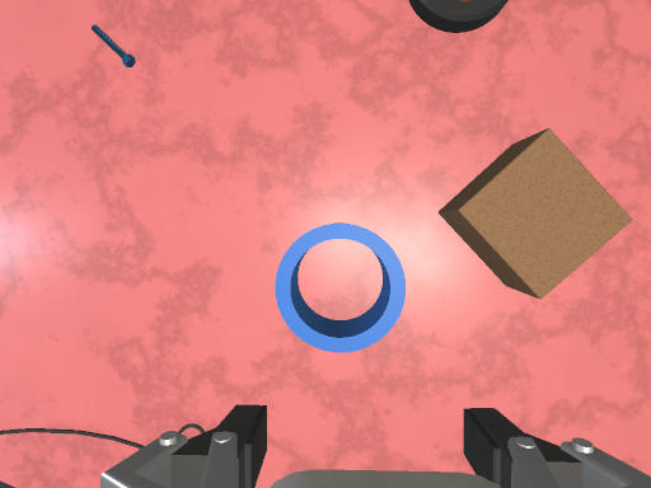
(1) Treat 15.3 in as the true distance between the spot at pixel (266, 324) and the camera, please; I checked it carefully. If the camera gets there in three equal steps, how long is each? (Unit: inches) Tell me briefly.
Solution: It works out to 5.1 in.
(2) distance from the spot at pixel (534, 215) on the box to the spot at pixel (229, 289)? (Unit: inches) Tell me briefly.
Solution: I get 12.1 in.
